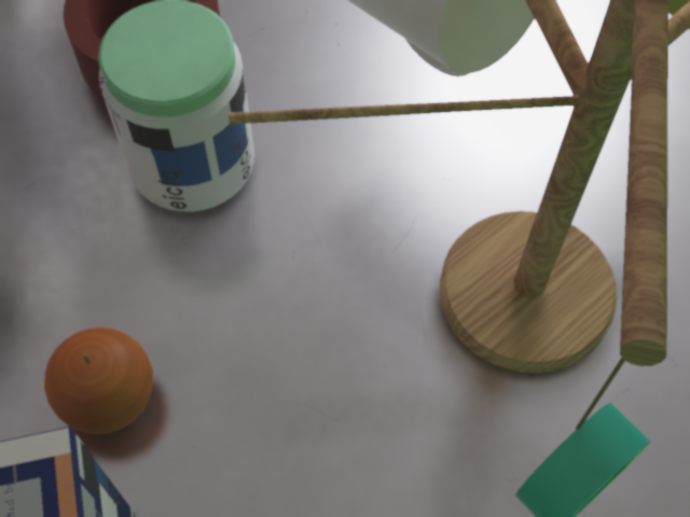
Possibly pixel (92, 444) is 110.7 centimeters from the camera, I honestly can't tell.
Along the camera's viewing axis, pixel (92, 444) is 59.2 centimeters out.
